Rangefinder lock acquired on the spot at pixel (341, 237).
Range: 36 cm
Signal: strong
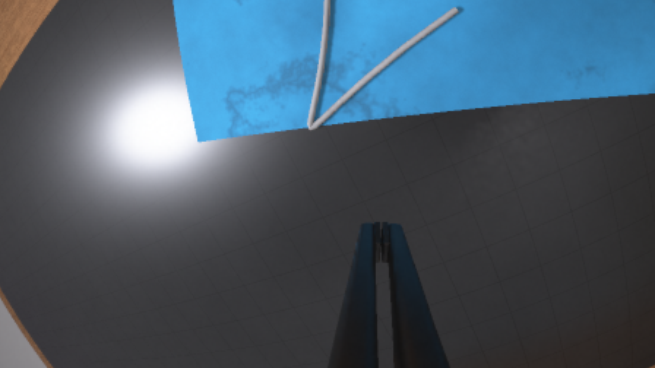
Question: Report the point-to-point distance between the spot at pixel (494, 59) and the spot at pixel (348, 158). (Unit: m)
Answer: 0.152

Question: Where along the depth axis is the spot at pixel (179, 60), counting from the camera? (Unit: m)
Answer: 0.343

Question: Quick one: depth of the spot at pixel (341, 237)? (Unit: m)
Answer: 0.36

